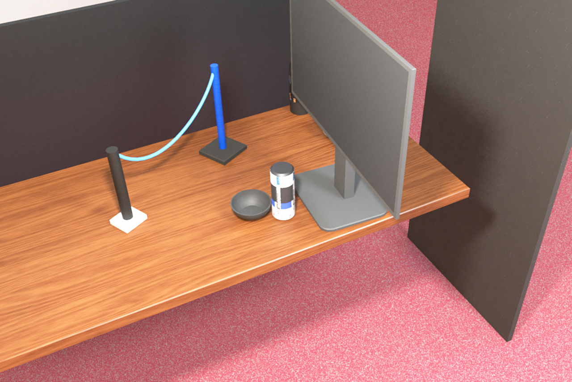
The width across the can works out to 5 cm.
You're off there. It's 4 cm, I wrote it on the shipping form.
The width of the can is 4 cm.
